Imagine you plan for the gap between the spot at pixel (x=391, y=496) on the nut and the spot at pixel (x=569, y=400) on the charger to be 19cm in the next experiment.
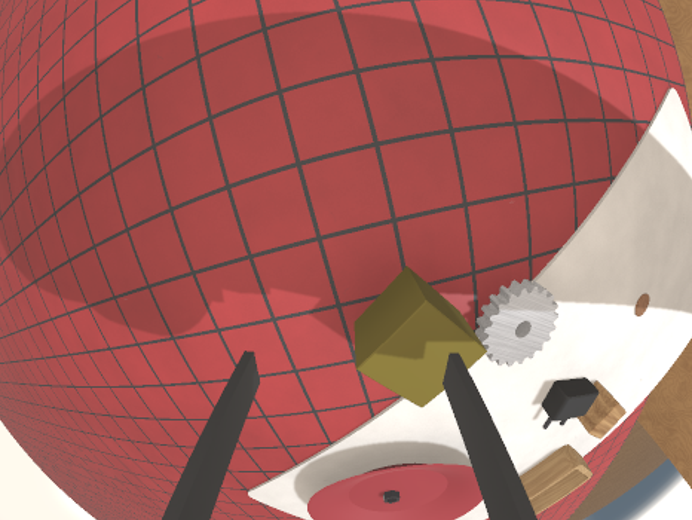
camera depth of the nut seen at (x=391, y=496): 18cm
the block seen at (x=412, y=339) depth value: 10cm
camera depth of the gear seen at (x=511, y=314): 13cm
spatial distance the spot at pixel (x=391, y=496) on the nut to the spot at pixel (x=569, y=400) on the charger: 15cm
